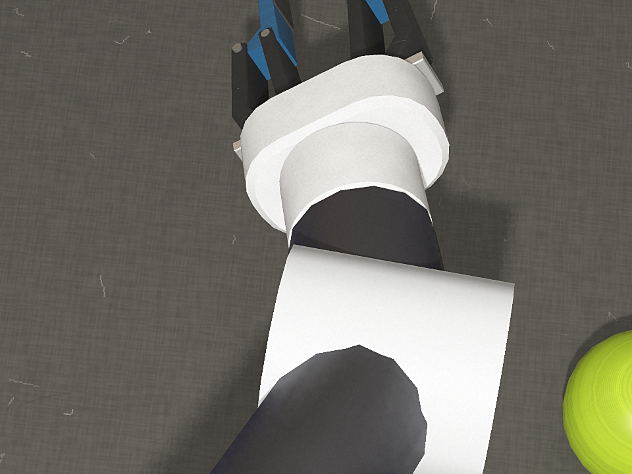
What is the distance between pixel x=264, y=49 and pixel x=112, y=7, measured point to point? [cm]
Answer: 19.5 cm
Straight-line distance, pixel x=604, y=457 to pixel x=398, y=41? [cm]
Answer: 22 cm
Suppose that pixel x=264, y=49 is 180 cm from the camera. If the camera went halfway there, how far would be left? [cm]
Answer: 90 cm
